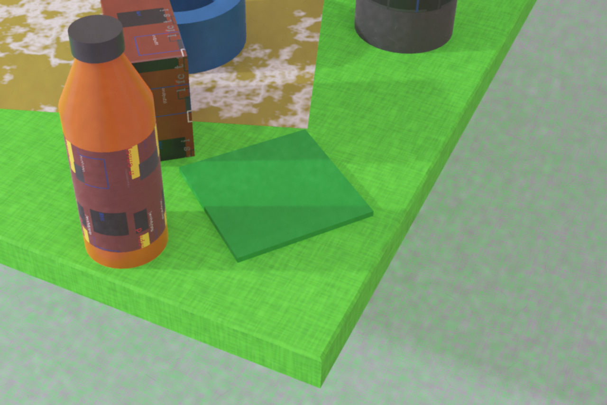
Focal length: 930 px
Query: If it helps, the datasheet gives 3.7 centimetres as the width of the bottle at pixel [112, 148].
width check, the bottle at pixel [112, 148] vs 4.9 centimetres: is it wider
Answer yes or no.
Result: No.
